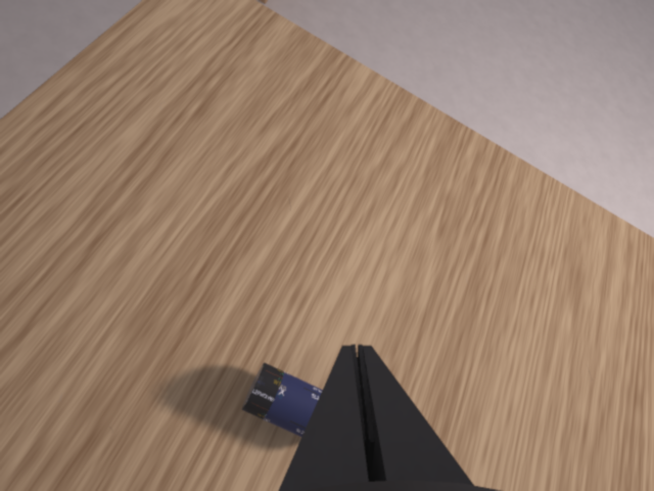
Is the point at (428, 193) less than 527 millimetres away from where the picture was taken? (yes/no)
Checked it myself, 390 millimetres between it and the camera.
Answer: Yes
